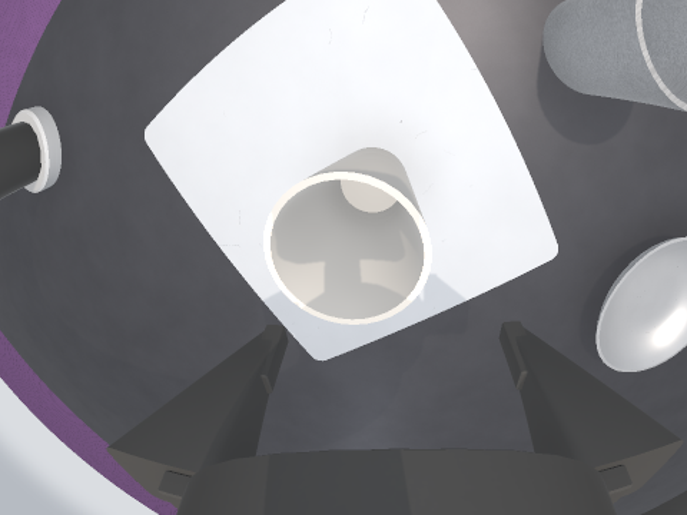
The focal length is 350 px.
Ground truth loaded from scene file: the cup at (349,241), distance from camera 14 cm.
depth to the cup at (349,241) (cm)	14
